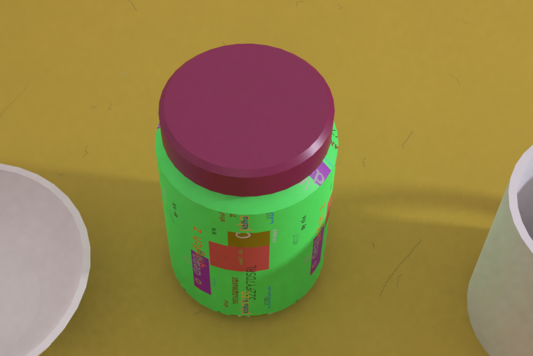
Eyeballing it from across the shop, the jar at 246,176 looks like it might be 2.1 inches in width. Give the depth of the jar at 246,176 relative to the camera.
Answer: About 11.7 inches.
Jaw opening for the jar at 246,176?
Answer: About 2.5 inches.
